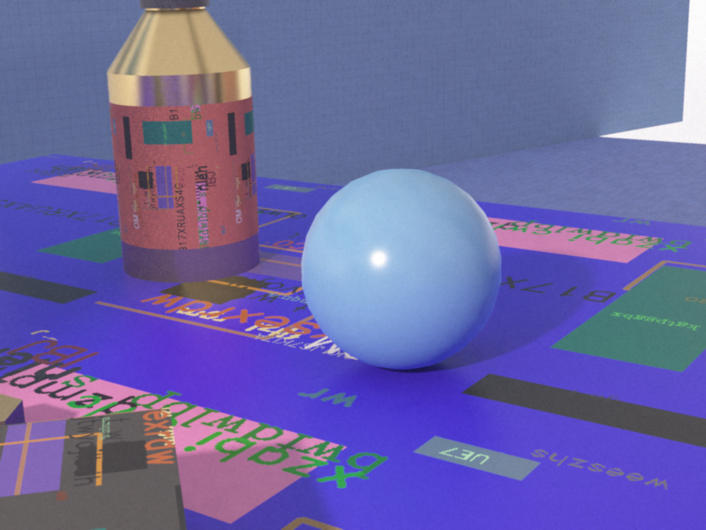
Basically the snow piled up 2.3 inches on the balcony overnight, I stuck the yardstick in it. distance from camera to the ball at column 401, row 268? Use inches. 12.7
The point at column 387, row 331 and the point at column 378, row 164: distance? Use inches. 149.4
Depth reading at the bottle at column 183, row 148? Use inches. 17.7
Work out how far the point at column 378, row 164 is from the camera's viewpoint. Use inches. 161.5
